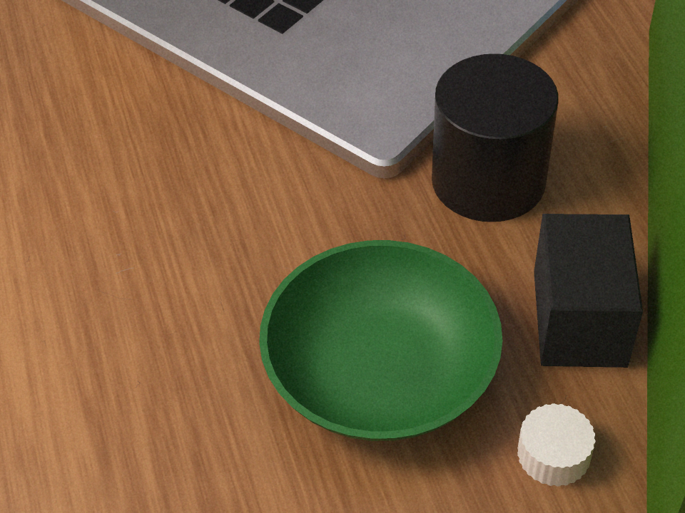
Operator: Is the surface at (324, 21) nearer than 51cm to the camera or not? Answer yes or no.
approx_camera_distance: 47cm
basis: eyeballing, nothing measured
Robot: no
